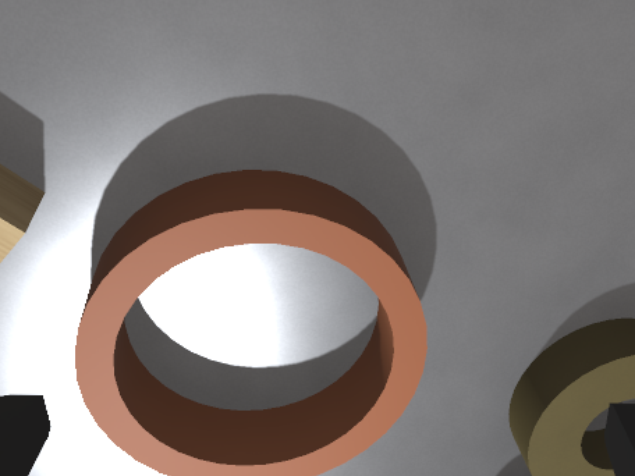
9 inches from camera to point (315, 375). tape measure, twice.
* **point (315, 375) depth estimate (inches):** 9
